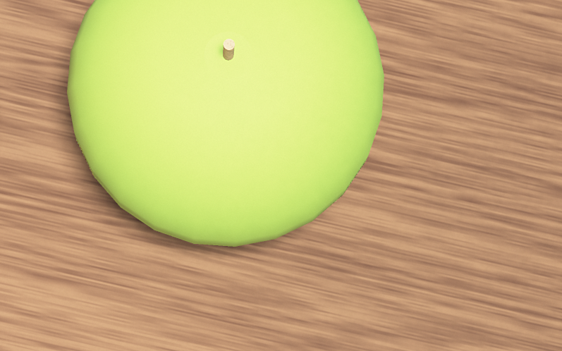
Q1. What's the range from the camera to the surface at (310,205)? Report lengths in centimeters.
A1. Estimated at 50.8 cm.

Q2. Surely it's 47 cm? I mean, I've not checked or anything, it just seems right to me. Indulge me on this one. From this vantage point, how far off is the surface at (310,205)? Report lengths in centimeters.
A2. The depth is 50.8 cm.

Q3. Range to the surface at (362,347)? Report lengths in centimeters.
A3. Roughly 54.9 cm.

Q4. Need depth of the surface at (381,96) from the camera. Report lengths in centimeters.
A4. That's 51.9 cm.

